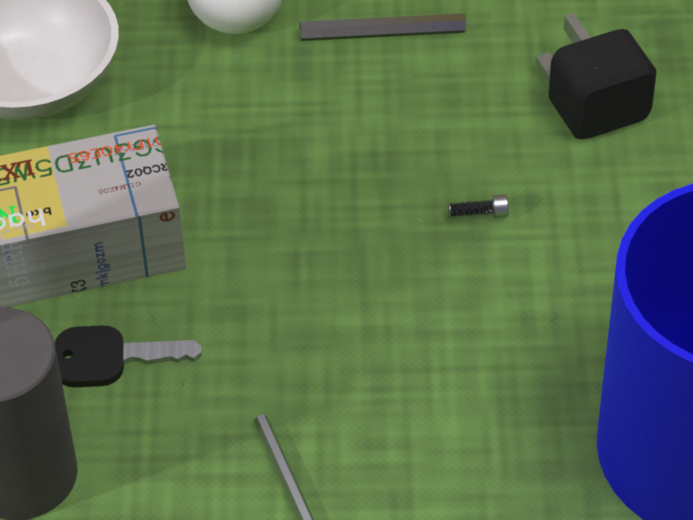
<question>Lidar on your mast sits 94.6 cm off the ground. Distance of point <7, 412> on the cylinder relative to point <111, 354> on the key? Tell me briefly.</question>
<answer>9.8 cm or so.</answer>
